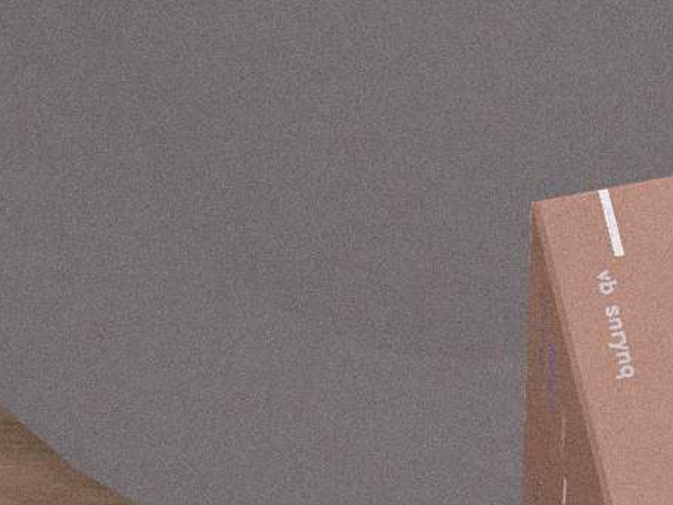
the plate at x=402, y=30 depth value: 22.4 in
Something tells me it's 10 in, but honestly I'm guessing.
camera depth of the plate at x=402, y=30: 22.4 in
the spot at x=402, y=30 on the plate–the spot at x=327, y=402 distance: 3.1 in
